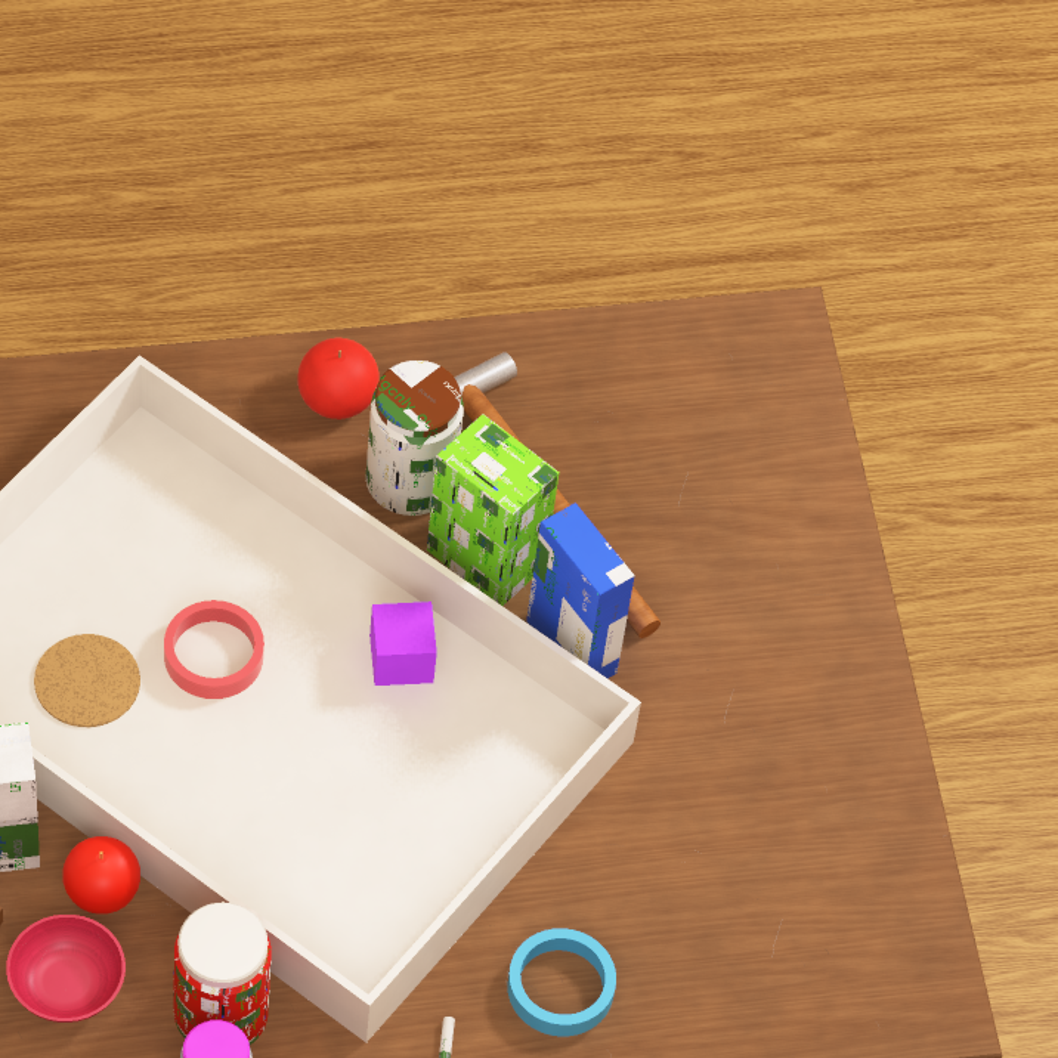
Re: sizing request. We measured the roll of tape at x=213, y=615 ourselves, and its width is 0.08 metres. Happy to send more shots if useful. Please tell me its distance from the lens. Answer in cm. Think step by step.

Physical span ≈ 8.0 cm (from the question)
Endpoints: (164, 649), (263, 649)
Span in pixels = 263 − 164 = 99 px
Focal length ≈ 4230 px
Distance from the camera = focal length × physical span / span in pixels = 4230 × 8.0 / 99 = 341.8 cm
